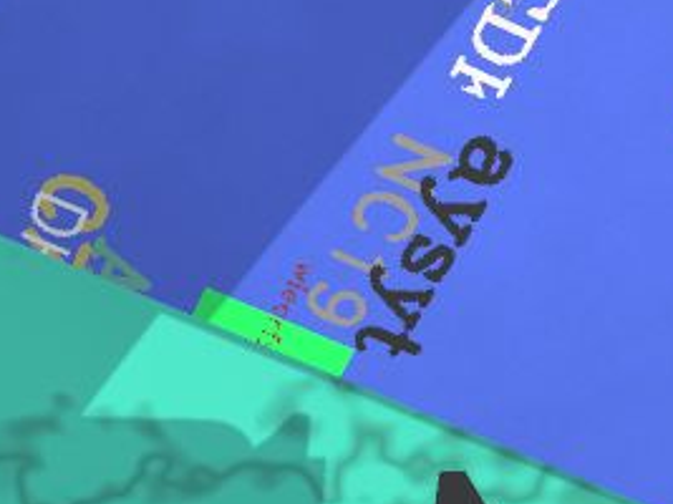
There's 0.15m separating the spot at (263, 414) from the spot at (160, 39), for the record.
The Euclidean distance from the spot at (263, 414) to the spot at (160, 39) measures 0.15m.
